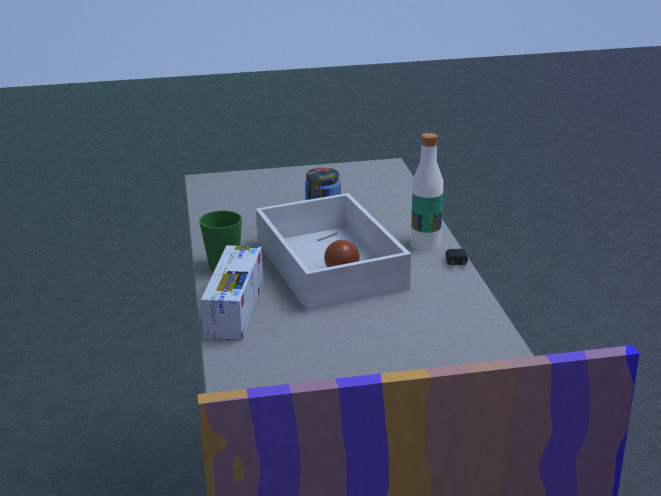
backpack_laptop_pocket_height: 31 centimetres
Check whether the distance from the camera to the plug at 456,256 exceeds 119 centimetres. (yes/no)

Yes.

